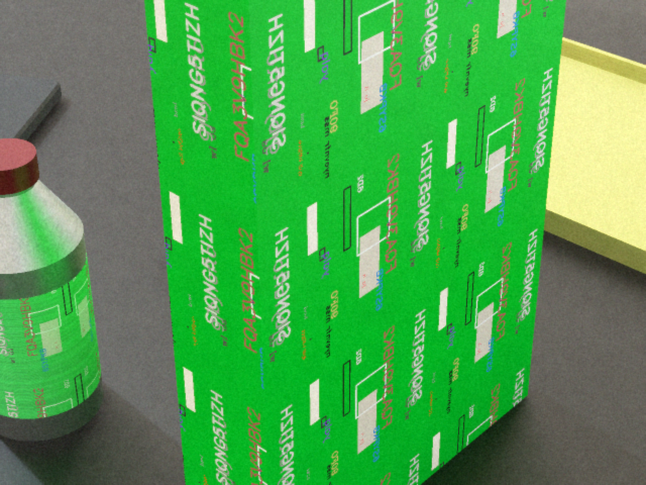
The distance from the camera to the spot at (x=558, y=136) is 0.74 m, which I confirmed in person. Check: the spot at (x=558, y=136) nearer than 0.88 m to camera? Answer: Yes.
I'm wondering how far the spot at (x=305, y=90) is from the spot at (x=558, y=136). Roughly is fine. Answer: 0.38 m.
